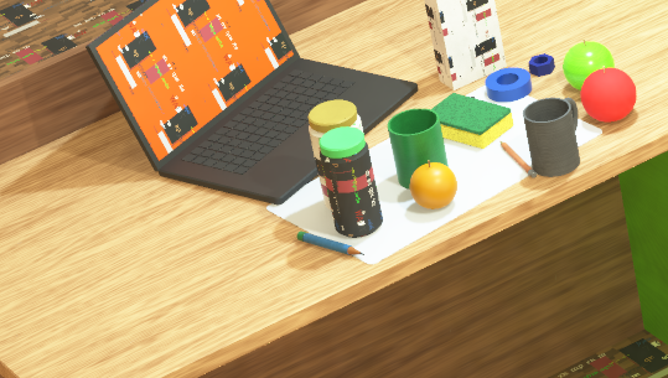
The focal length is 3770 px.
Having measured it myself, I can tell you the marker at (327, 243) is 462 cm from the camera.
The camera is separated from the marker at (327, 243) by 462 cm.
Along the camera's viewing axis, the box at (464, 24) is 488 cm out.
